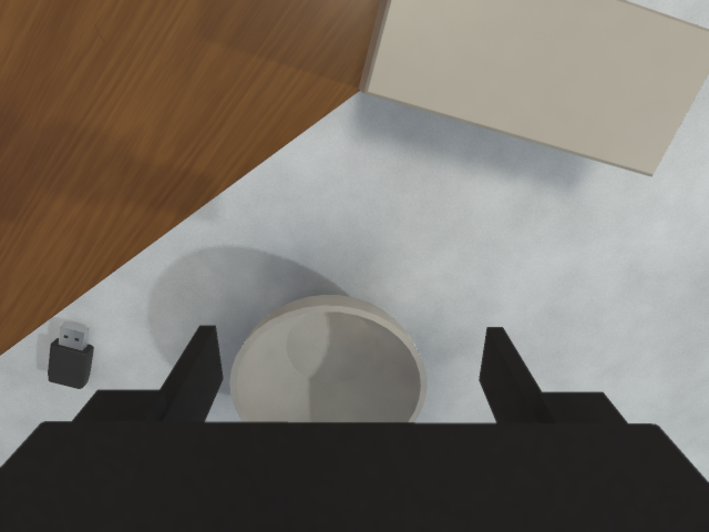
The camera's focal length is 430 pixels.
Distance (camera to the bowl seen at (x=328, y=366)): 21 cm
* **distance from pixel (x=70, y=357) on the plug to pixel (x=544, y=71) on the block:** 22 cm
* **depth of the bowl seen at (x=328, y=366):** 21 cm
